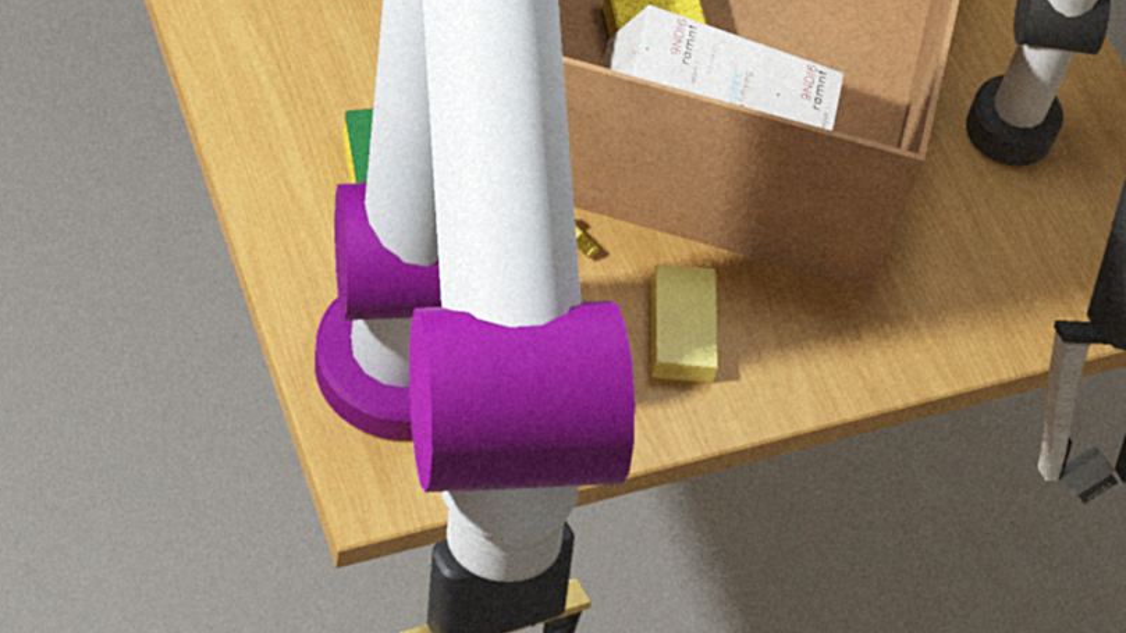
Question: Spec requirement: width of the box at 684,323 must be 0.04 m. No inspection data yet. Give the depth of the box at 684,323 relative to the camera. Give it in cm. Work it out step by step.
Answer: Real size ~ 4.7 cm
Edge pixels: (652, 323), (716, 323)
Size in the image = 716 - 652 = 64 px
Focal length ~ 2630 px
Depth = focal length * real size / size in the image = 2630 * 4.7 / 64 = 193.1 cm
